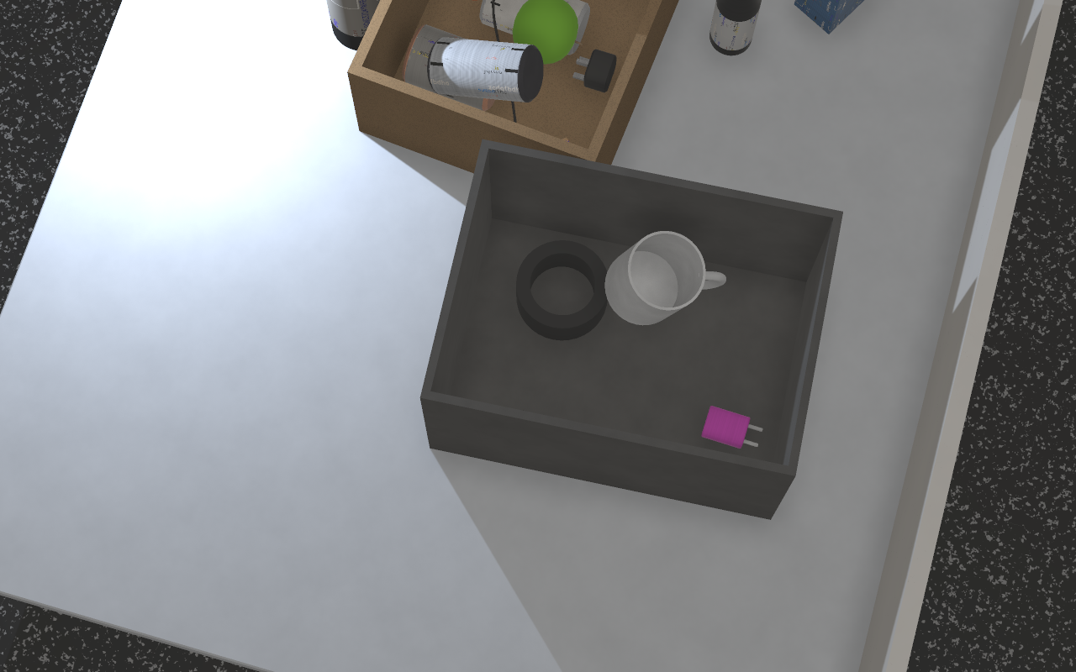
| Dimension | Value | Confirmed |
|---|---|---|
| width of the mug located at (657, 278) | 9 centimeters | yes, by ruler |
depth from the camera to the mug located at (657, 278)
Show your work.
Actual size = 9.0 cm (as stated)
Opposite edges: (609, 304), (699, 251)
Size in pixels = √((699 − 609)² + (304 − 251)²) = 104 px
Focal length ≈ 1980 px
Distance from the camera = focal length × actual size ÷ size in pixels = 1980 × 9.0 ÷ 104 = 171.3 cm
